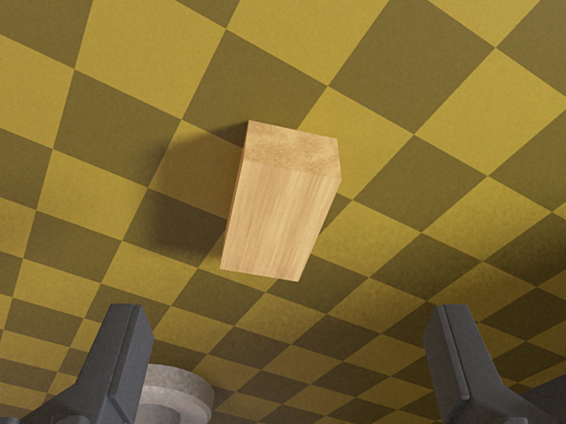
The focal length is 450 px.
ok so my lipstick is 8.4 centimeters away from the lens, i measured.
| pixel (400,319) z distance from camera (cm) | 29.2 |
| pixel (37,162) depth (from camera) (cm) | 20.8 |
